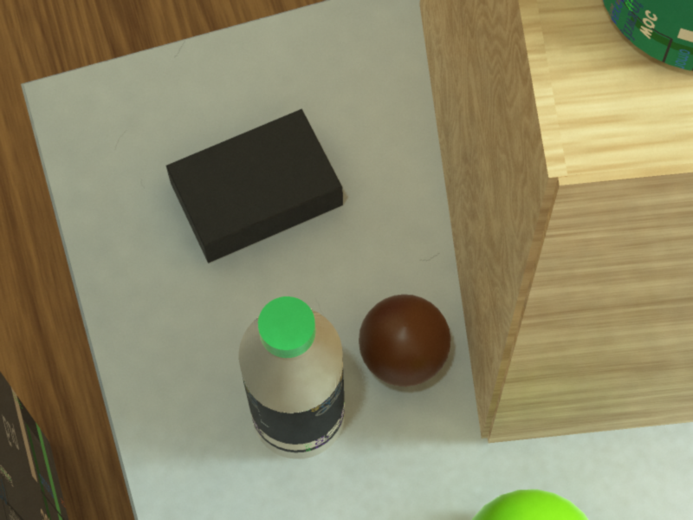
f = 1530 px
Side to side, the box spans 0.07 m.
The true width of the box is 0.07 m.
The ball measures 0.06 m across.
